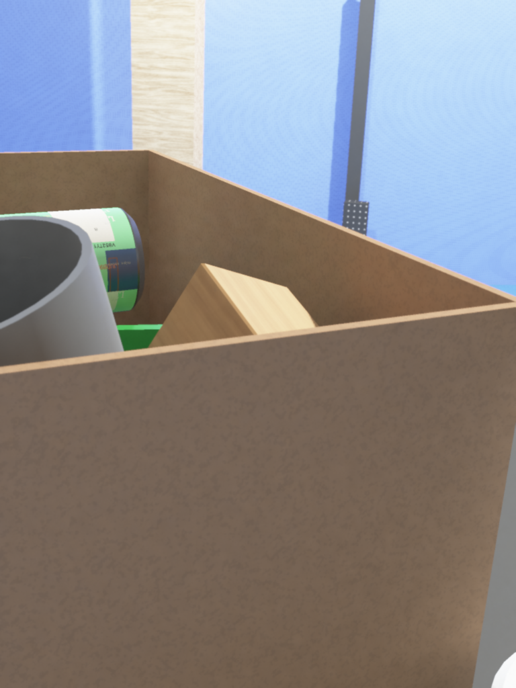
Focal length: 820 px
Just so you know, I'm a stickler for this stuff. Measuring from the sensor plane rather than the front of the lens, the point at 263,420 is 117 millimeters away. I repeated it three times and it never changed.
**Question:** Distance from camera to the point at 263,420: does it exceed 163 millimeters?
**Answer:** No

